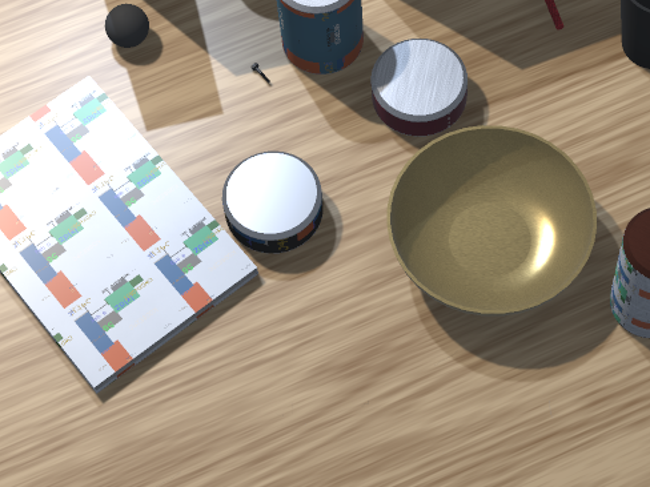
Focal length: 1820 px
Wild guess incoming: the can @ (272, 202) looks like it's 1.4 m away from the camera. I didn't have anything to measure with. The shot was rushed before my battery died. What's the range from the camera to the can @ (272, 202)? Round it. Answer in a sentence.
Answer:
The depth is 1.5 m.
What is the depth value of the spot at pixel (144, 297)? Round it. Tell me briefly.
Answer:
1.5 m, roughly.
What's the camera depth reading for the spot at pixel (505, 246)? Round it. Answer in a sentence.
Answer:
Its depth is about 1.5 m.
